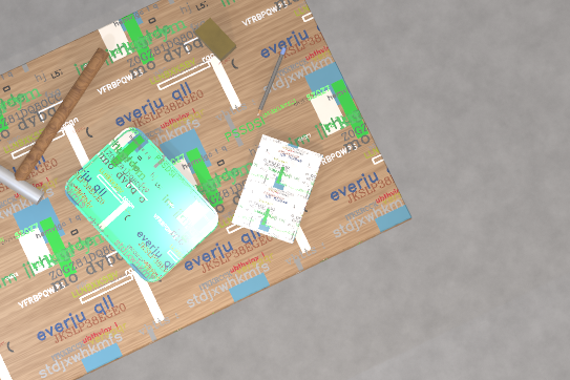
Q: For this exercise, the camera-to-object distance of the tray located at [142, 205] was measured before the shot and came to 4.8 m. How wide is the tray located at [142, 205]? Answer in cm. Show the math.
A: Distance from the camera ≈ 480.0 cm (as stated)
Edges: (95, 154), (187, 254)
Size in the image = √((187 − 95)² + (254 − 154)²) = 136 px
Focal length ≈ 2580 px
Physical size = distance from the camera × size in the image / focal length = 480.0 × 136 / 2580 = 25.3 cm
